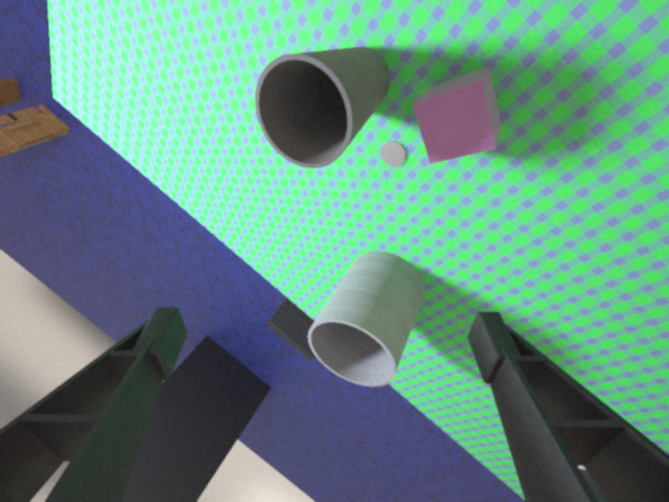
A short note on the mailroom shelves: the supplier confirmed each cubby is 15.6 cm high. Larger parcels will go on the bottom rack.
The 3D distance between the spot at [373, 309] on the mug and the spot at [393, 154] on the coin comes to 13.8 cm.
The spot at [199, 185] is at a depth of 44.5 cm.
